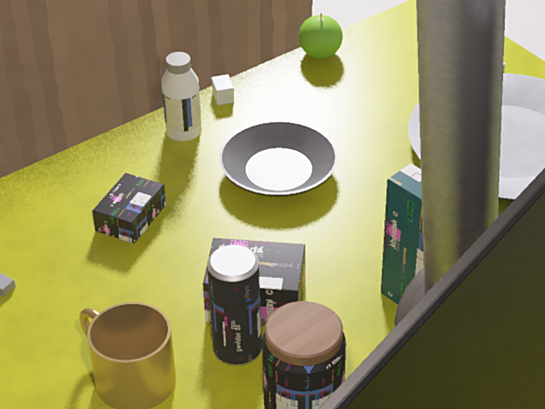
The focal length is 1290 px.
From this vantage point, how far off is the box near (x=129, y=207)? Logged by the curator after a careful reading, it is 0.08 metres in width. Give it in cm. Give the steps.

Actual span = 8.0 cm (given)
Edge pixels: (107, 234), (151, 180)
Span in the image = √((151 - 107)² + (234 - 180)²) = 70 px
Depth = focal length · actual span / span in the image = 1290 · 8.0 / 70 = 147.4 cm
